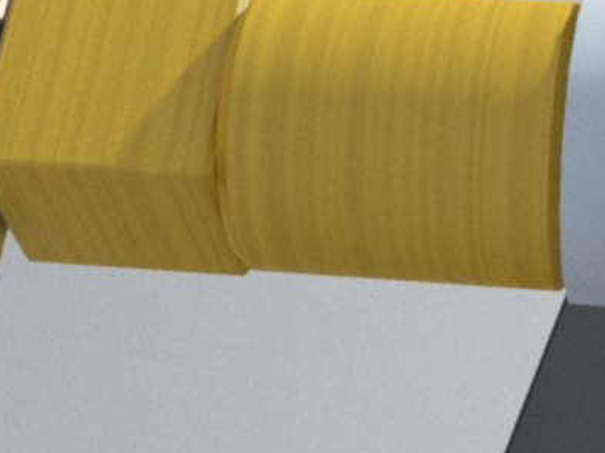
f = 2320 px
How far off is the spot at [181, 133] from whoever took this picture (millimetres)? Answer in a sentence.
The range from the camera to the spot at [181, 133] is 506 millimetres.
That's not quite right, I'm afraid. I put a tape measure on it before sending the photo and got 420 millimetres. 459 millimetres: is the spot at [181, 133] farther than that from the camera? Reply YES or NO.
NO
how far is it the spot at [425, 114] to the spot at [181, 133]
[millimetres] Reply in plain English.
Straight-line distance, the spot at [425, 114] to the spot at [181, 133]: 45 millimetres.
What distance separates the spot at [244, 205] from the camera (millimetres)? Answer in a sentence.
The camera is separated from the spot at [244, 205] by 418 millimetres.
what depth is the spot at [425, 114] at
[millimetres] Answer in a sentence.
Along the camera's viewing axis, the spot at [425, 114] is 407 millimetres out.
